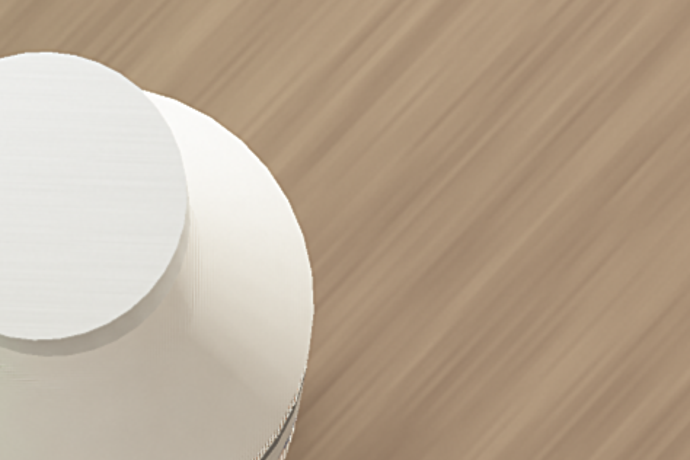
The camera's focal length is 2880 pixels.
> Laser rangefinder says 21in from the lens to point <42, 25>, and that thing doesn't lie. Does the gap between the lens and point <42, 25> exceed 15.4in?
yep
